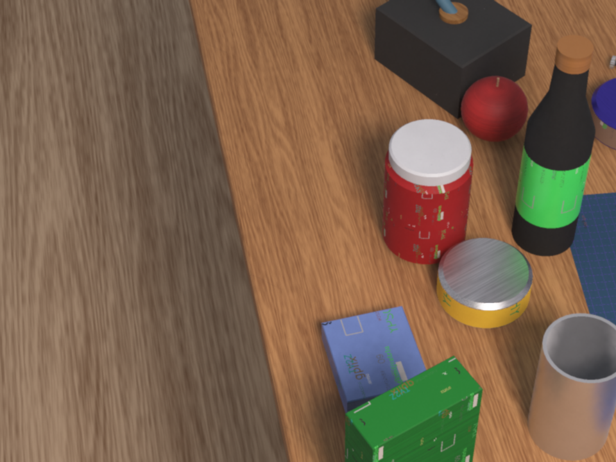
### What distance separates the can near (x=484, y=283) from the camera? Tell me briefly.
Somewhere near 1154 mm.

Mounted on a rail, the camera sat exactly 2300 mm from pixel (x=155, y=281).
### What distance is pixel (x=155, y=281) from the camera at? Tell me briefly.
Depth: 2300 mm.

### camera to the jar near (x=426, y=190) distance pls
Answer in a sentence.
The camera is 1134 mm from the jar near (x=426, y=190).

